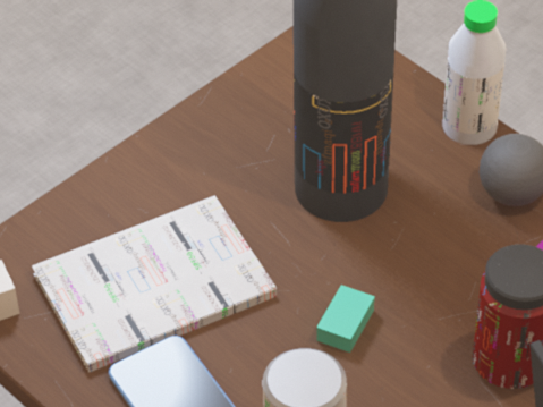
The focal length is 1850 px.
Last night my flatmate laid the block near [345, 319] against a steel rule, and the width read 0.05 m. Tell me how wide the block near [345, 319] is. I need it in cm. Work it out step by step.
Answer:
Physical size = 5.0 cm (as stated)
So the width is 5.0 cm.
